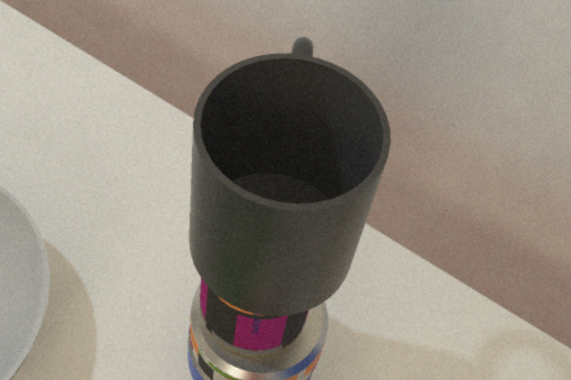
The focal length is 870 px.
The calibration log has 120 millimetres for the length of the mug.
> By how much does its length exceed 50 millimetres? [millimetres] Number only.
70
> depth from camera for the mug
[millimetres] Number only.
434
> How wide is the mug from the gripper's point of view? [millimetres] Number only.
77
